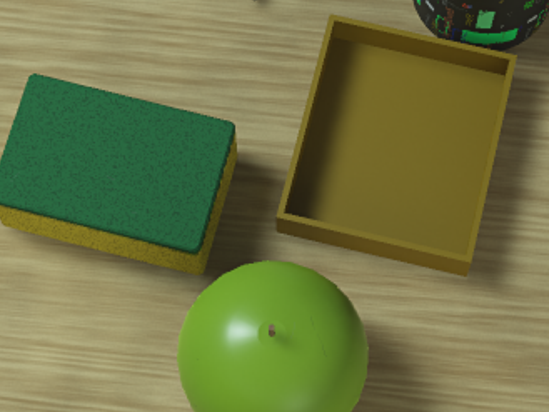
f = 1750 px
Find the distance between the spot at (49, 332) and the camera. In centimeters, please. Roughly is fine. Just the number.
78

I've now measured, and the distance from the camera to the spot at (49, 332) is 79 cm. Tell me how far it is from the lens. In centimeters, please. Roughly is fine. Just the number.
79

